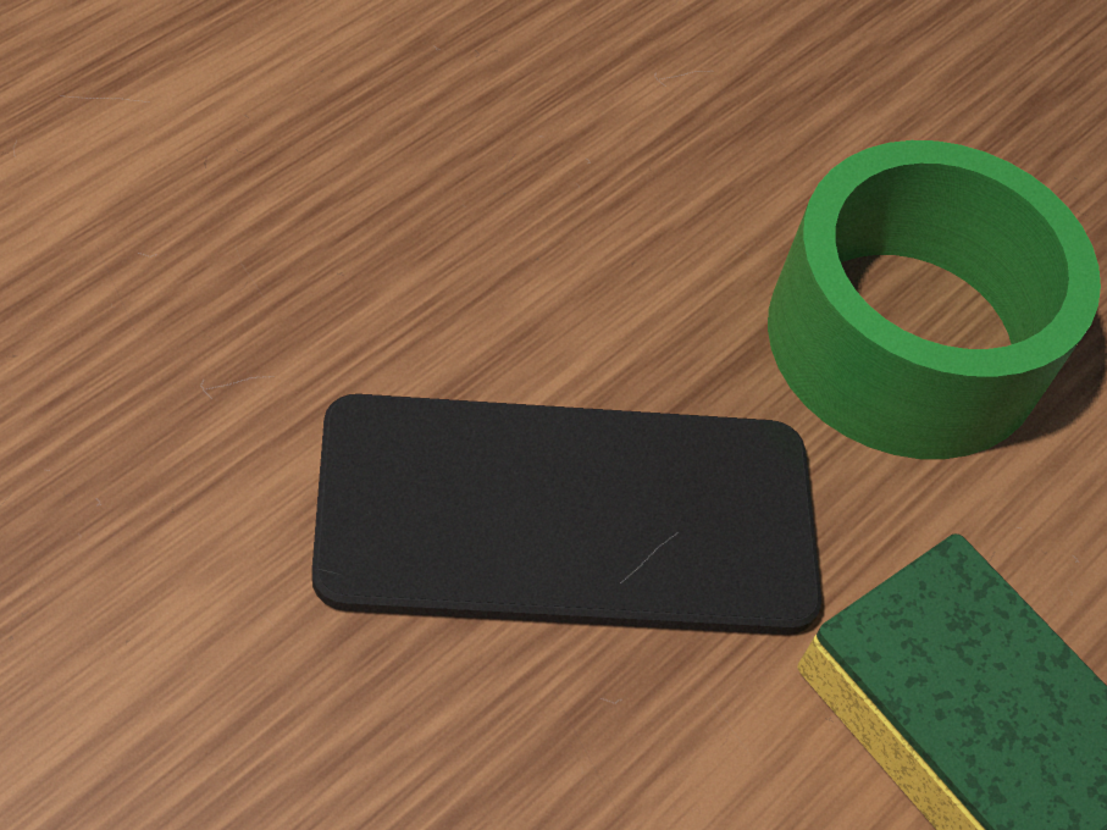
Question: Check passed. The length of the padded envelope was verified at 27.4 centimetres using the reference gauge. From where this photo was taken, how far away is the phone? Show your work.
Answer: Actual size ≈ 15.5 cm
Endpoints: (318, 500), (814, 527)
Size in pixels = √((814 - 318)² + (527 - 500)²) = 497 px
Focal length ≈ 1610 px
Depth = focal length × actual size / size in pixels = 1610 × 15.5 / 497 = 50.2 cm
